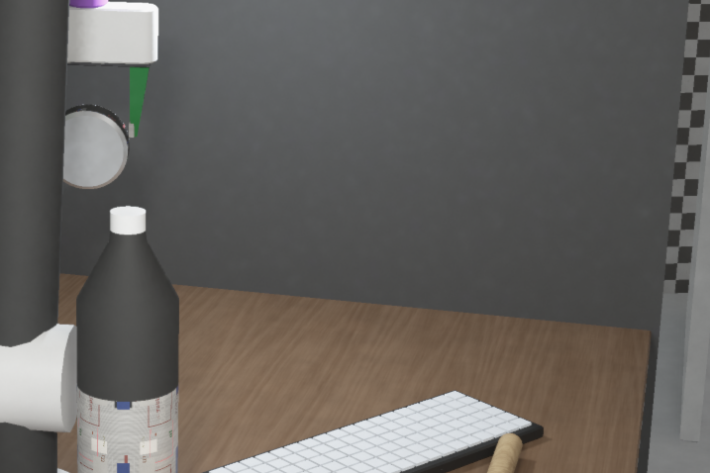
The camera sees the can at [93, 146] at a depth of 1.87 metres.
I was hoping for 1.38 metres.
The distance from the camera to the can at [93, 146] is 1.87 metres.
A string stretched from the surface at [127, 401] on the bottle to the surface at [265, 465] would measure 0.26 metres.
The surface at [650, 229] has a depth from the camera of 2.18 metres.
